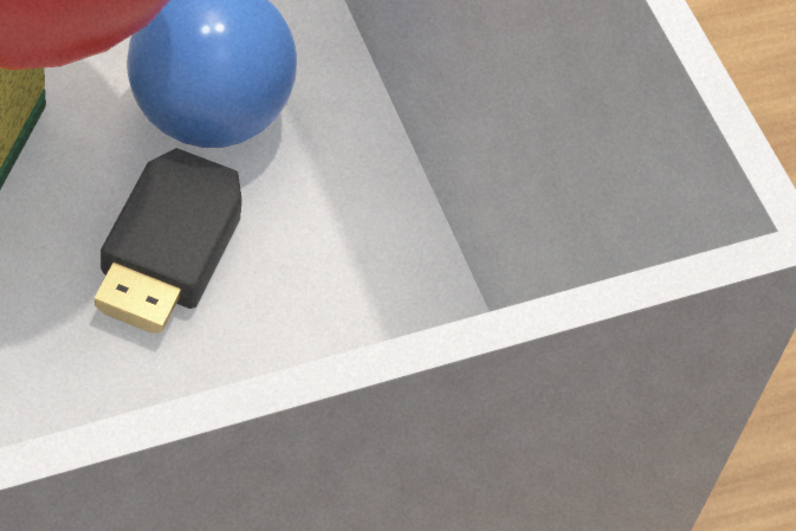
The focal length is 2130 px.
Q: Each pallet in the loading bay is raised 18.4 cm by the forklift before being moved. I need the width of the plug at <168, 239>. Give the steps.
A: Distance from the camera ≈ 40.7 cm
Edges: (118, 216), (217, 265)
Size in pixels = √((217 − 118)² + (265 − 216)²) = 110 px
Real size = distance from the camera × size in pixels / focal length = 40.7 × 110 / 2130 = 2.1 cm
